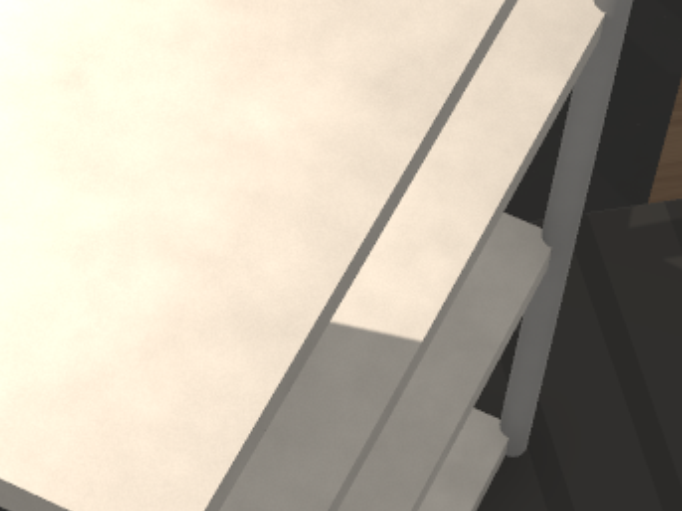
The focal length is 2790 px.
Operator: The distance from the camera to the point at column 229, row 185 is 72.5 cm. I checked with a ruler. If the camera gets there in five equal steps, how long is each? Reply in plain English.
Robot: Going by the figure you gave, it's 14.5 cm.
